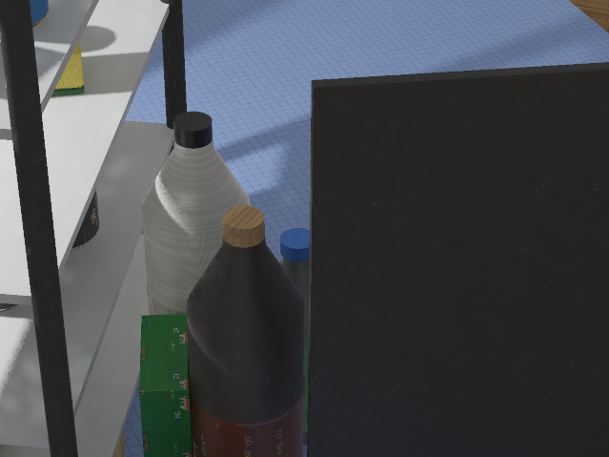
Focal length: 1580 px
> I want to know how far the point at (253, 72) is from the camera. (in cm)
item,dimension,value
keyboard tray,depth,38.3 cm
The depth is 193.6 cm.
